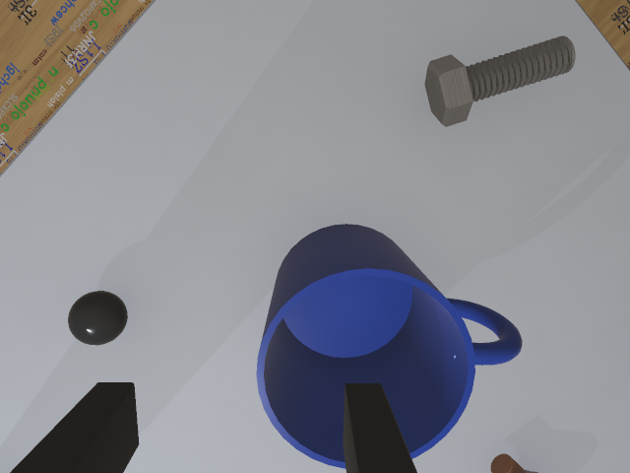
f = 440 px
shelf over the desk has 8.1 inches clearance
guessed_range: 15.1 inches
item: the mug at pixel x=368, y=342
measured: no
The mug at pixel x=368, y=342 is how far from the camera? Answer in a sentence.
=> The mug at pixel x=368, y=342 is at a depth of 11 inches.
